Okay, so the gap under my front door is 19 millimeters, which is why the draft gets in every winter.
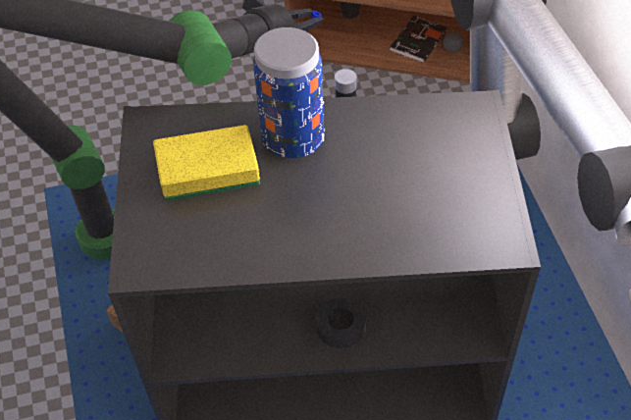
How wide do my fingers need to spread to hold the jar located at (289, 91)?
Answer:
about 70 millimeters
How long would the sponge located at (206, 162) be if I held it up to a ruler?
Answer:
about 106 millimeters
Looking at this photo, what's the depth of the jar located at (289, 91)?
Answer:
about 962 millimeters
